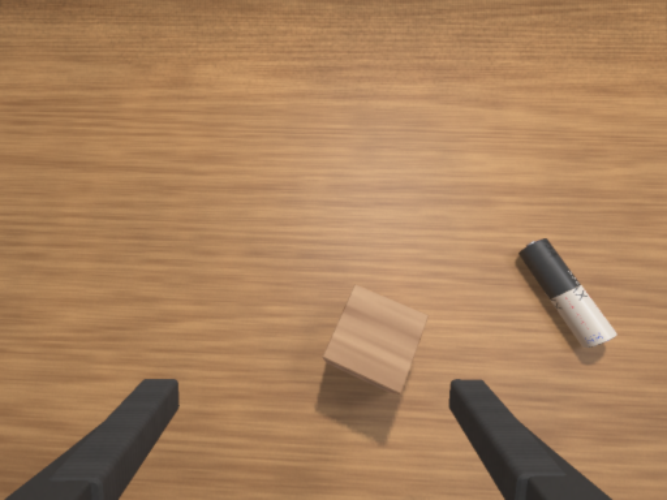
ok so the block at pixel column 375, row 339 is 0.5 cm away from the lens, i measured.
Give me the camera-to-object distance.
That 0.5 cm doesn't fit this picture. I'd estimate 13.5 cm.
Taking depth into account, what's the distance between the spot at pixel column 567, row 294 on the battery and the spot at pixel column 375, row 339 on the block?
9.2 cm.
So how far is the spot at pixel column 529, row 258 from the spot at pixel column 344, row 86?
14.7 cm.
